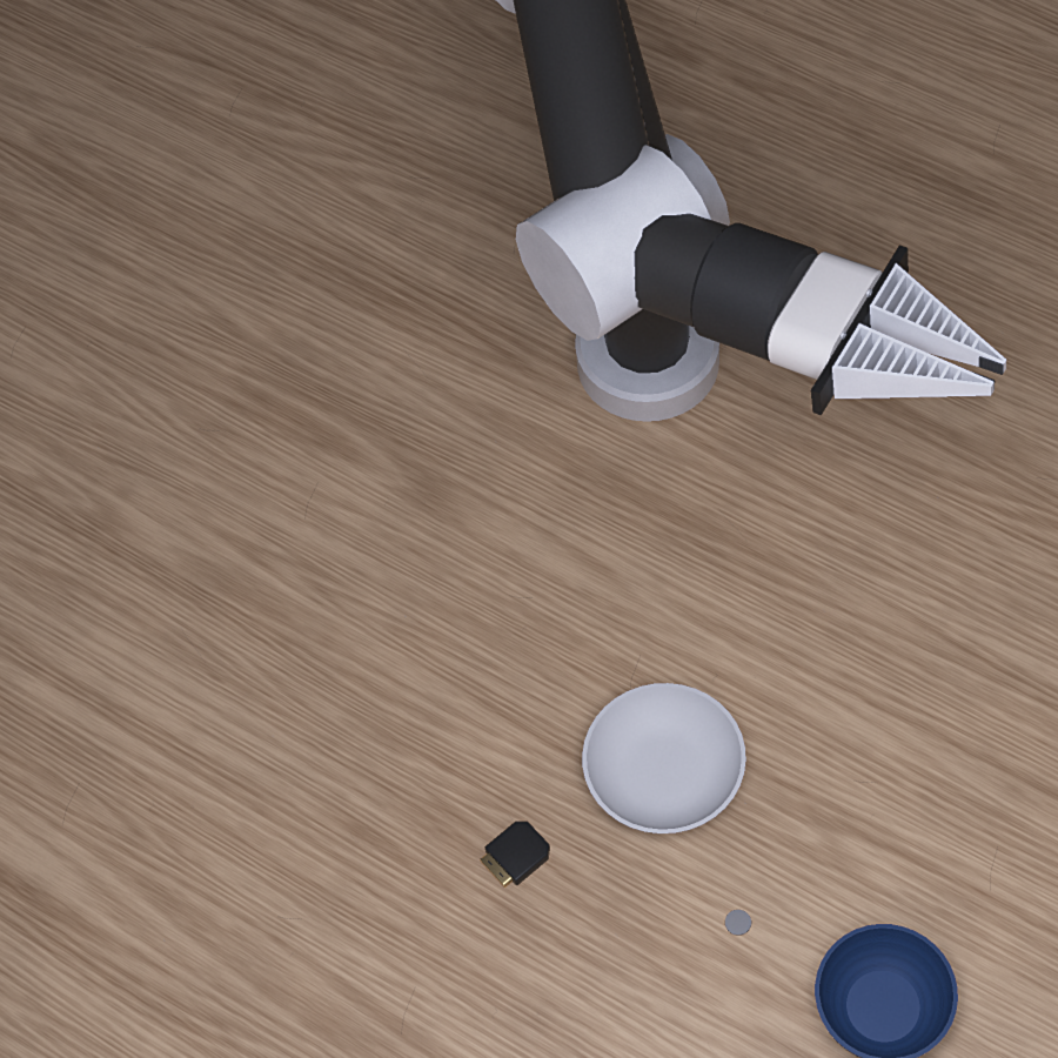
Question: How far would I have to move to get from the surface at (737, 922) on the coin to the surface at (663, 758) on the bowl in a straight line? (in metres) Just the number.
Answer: 0.13

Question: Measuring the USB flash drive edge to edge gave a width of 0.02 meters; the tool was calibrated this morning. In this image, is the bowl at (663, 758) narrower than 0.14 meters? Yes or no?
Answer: yes

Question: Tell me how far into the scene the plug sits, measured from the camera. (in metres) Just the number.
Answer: 1.46

